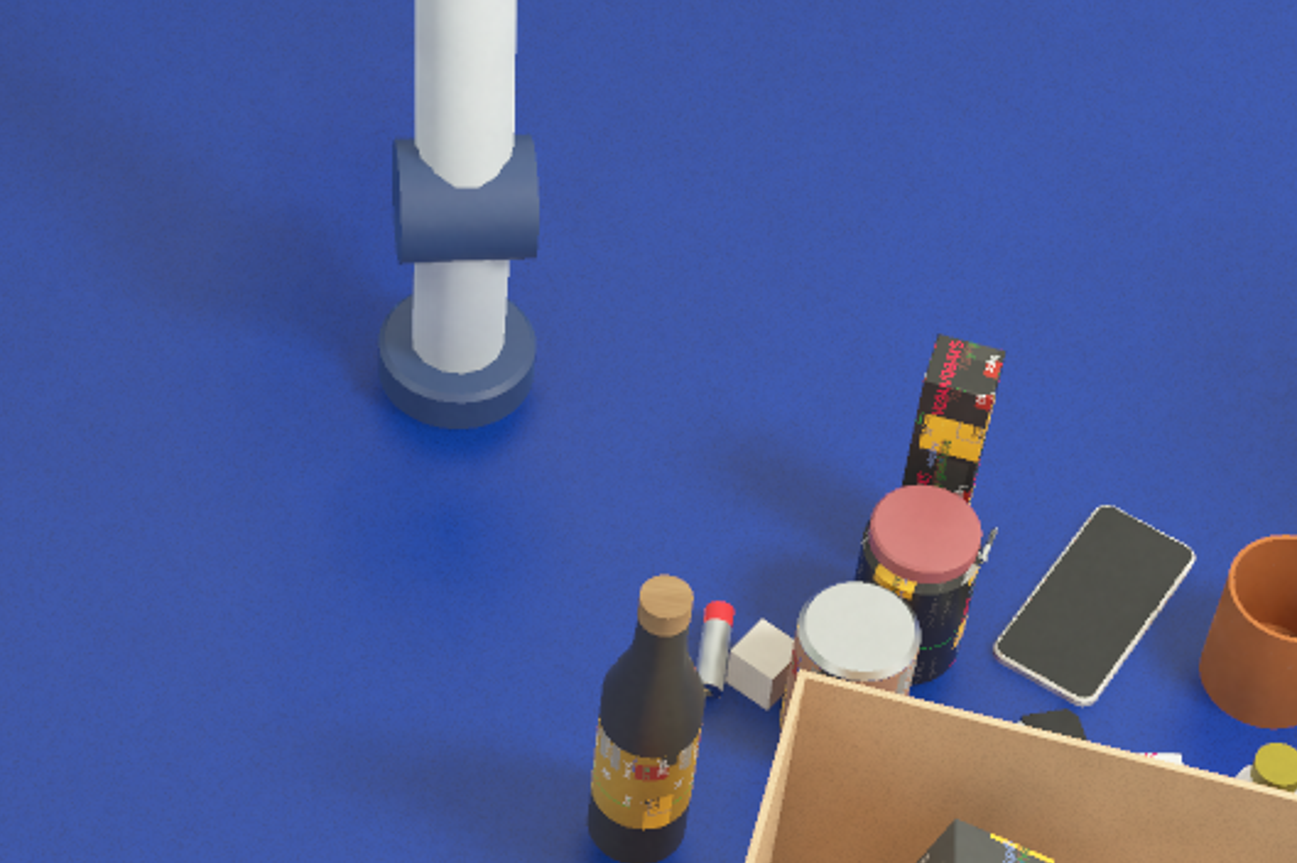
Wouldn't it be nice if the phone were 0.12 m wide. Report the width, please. 0.07 m
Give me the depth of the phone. 2.25 m
